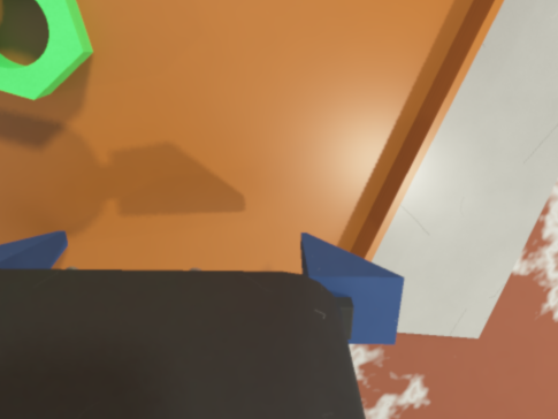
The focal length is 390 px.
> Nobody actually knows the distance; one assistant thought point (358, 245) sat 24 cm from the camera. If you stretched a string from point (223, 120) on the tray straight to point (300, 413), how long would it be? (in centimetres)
approximately 12.6 cm
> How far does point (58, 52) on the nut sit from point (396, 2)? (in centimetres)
approximately 13.2 cm
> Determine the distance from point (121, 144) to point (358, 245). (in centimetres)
approximately 12.1 cm
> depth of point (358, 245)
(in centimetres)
approximately 20.1 cm
